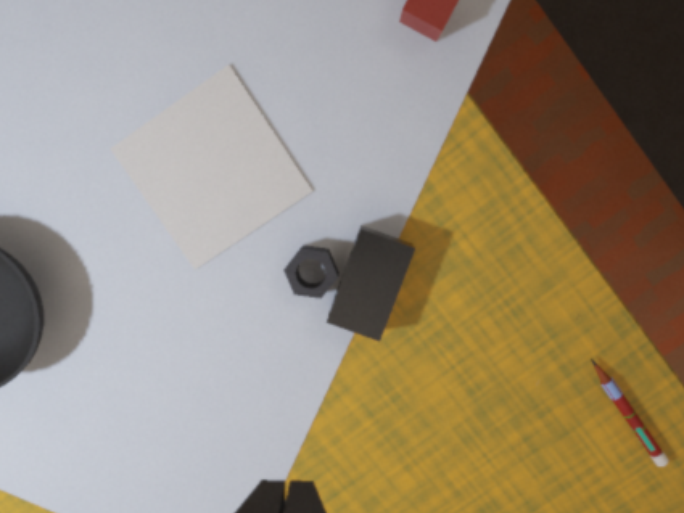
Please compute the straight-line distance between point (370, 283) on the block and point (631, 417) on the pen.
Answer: Approximately 20.8 cm.
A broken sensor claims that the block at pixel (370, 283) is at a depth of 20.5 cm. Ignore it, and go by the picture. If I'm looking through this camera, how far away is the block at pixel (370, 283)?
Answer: Approximately 34.6 cm.
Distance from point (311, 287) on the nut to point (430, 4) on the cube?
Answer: Approximately 19.2 cm.
